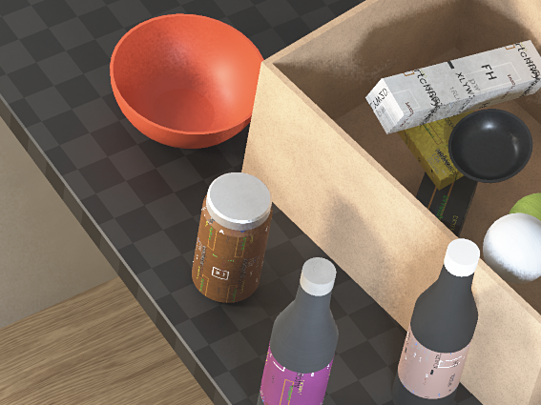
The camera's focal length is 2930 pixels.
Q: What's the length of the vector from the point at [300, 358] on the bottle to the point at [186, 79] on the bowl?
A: 0.46 m.
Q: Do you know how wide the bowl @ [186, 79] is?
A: 0.15 m.
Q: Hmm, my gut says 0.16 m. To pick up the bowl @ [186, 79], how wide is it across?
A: 0.15 m.
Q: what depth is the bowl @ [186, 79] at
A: 2.99 m.
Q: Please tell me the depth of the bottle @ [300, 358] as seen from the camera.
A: 2.64 m.
